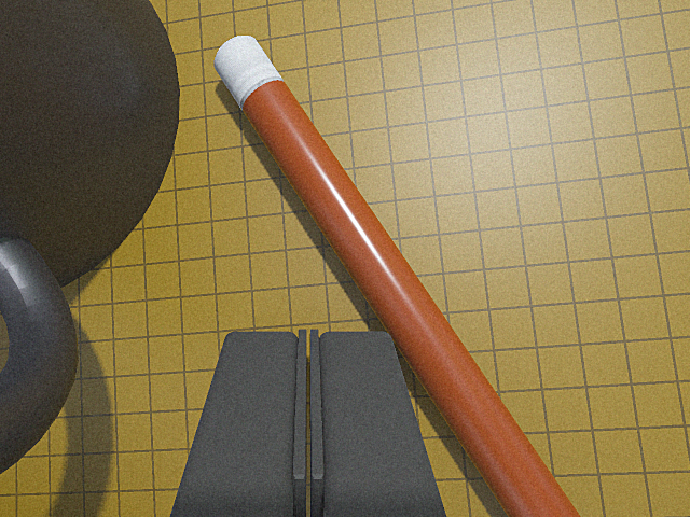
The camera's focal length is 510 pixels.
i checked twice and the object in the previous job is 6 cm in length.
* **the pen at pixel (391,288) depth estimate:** 9 cm
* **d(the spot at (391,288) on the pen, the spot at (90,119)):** 6 cm
